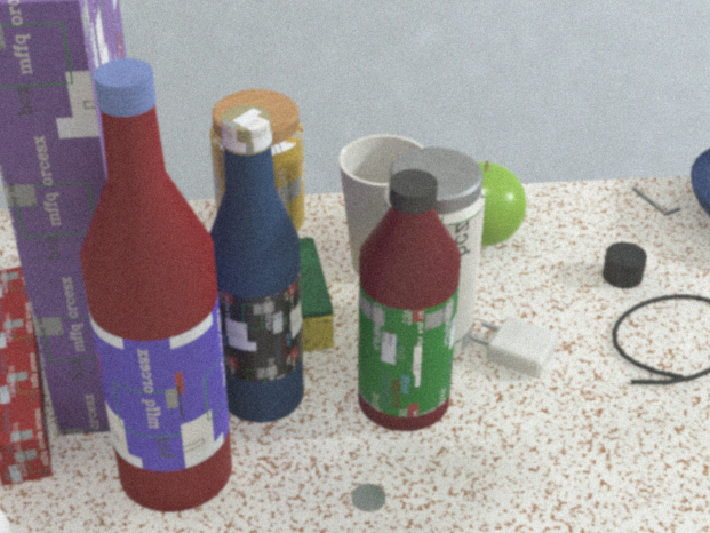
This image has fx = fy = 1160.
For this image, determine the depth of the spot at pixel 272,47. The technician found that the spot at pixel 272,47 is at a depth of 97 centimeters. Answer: Along the camera's viewing axis, the spot at pixel 272,47 is 97 centimeters out.
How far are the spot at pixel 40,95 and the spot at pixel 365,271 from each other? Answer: The vector from the spot at pixel 40,95 to the spot at pixel 365,271 has a length of 17.5 centimeters.
